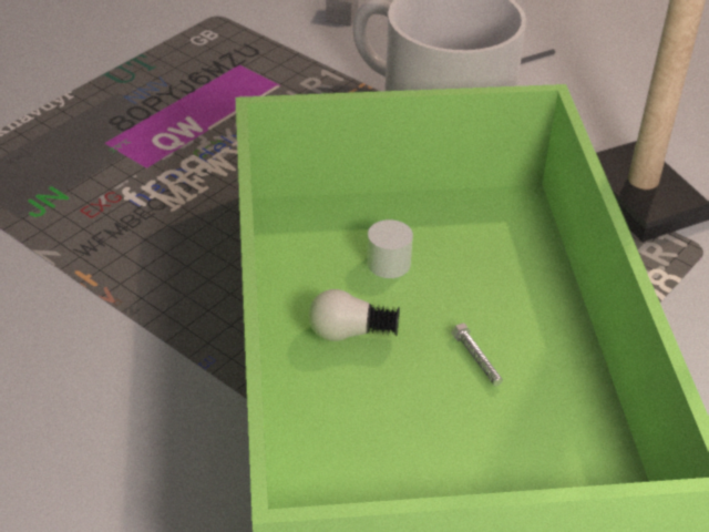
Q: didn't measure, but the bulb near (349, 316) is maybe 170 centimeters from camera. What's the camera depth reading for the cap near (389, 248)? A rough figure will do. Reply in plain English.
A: It's 64 centimeters away.
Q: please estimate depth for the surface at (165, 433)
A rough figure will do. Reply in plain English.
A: Estimated at 57 centimeters.
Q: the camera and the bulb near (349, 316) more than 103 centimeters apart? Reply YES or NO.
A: NO.
